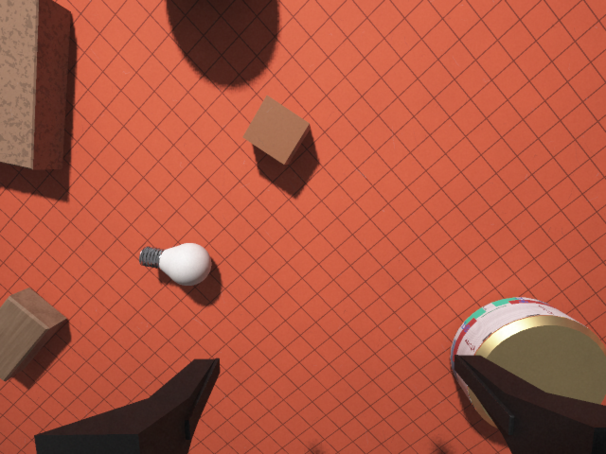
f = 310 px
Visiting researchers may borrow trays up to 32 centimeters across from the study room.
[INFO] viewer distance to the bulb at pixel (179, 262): 19.4 centimeters
